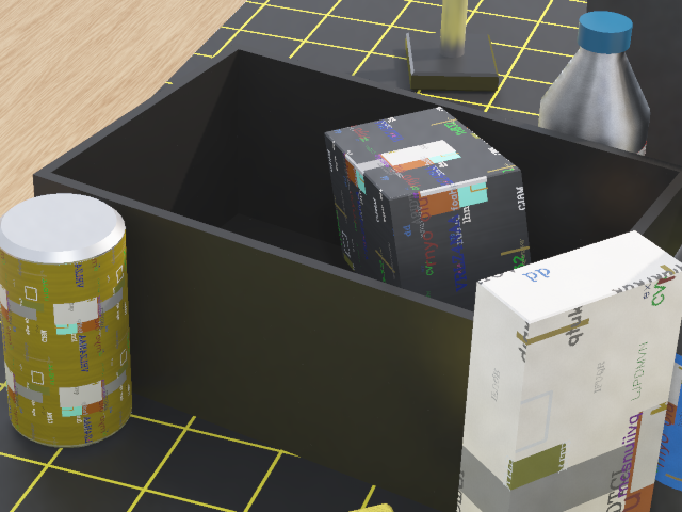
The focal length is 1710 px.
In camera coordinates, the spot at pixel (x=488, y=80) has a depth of 127.8 centimetres.
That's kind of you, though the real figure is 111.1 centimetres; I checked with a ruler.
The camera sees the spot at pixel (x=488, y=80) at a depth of 111.1 centimetres.
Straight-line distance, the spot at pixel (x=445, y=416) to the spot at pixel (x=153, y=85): 209.6 centimetres.
